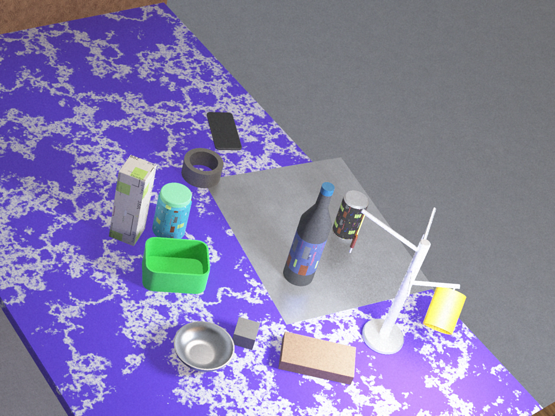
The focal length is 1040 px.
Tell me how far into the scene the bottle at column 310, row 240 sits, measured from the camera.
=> about 2.42 m
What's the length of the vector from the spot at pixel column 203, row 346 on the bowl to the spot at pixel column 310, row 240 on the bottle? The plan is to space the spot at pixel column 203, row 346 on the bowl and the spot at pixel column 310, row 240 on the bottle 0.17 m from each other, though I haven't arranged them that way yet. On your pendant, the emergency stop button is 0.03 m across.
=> about 0.35 m
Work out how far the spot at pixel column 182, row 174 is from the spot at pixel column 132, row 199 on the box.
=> about 0.33 m
